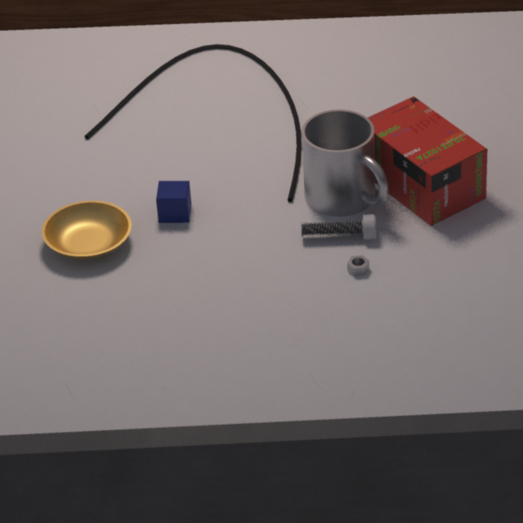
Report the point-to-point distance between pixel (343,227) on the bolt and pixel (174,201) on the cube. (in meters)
0.17
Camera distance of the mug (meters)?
1.99
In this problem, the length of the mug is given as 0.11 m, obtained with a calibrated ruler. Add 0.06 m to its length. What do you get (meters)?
0.17
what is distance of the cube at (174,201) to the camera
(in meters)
2.02
